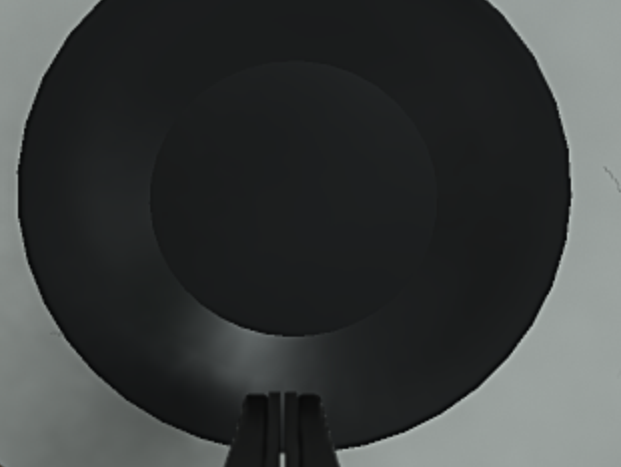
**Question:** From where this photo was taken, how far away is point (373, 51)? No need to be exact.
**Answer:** Around 0.22 m.

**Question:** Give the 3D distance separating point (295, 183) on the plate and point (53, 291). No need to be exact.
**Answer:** Around 0.08 m.

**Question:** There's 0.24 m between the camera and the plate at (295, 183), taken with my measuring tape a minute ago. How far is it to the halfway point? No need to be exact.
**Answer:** 0.12 m.

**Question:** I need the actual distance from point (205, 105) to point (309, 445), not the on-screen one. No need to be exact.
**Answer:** Around 0.14 m.

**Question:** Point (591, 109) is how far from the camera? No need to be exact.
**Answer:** Around 0.24 m.

